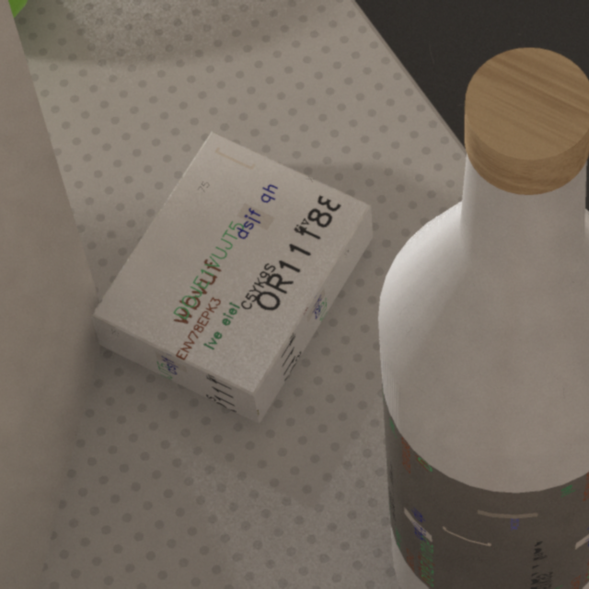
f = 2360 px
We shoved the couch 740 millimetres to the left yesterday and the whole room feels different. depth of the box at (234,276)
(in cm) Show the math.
Actual span ≈ 7.0 cm
Opposite edges: (151, 223), (317, 325)
Span in pixels = √((317 - 151)² + (325 - 223)²) = 195 px
Depth = focal length × actual span / span in pixels = 2360 × 7.0 / 195 = 84.7 cm
